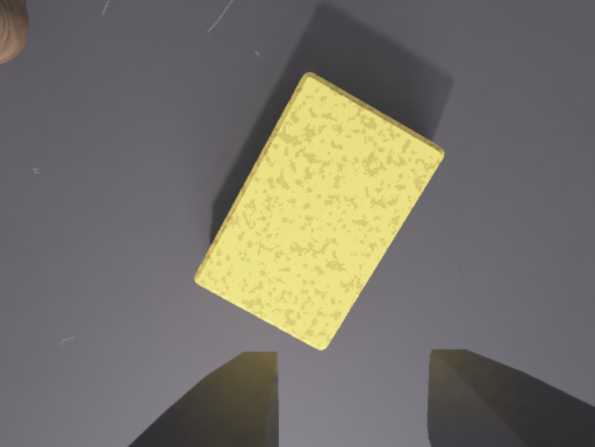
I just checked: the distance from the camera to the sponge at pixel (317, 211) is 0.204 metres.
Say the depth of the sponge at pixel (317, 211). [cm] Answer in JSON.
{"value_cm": 20.4}

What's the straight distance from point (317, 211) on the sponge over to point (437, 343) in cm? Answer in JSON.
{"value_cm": 9.3}

